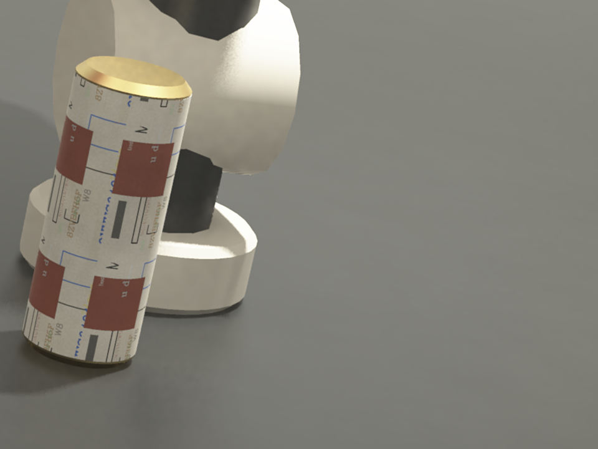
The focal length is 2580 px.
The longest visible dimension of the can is 14 cm.
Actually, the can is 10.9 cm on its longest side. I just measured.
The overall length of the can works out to 10.9 cm.
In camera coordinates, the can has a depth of 88.8 cm.
